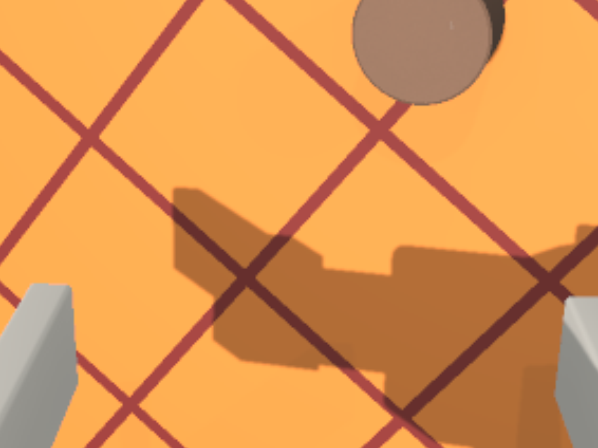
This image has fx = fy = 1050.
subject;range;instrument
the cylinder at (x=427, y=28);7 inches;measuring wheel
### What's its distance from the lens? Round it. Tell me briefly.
7 inches, going by the figure you gave.

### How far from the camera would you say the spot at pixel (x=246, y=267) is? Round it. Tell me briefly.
Depth: 9 inches.

